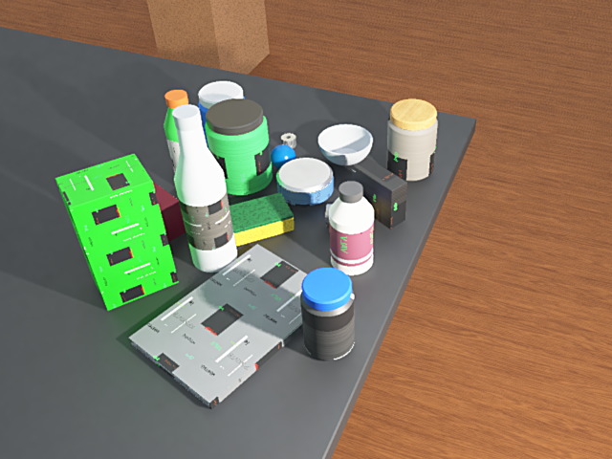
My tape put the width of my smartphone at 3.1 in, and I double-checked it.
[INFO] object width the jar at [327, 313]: 2.2 in.
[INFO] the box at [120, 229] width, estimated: 3.7 in.
